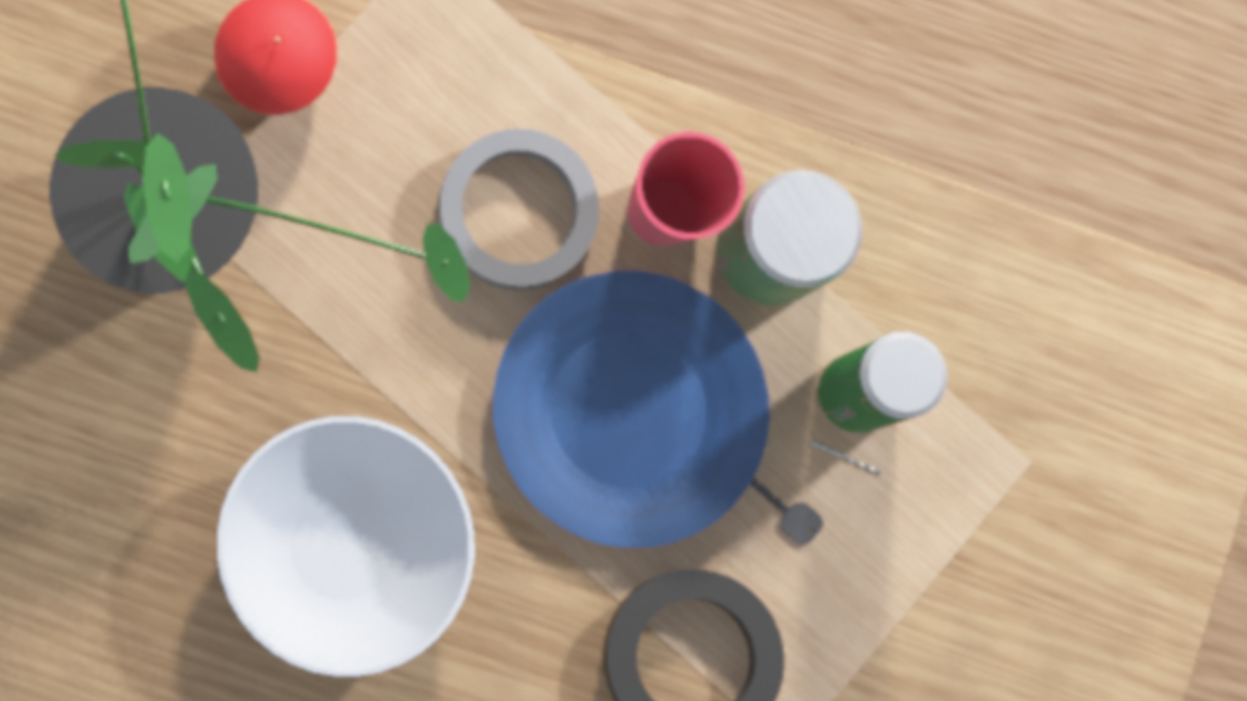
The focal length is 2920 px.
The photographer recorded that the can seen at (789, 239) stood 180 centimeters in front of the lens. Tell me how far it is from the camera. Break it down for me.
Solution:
Depth = 180.0 cm, as given
Answer: 180.0 cm
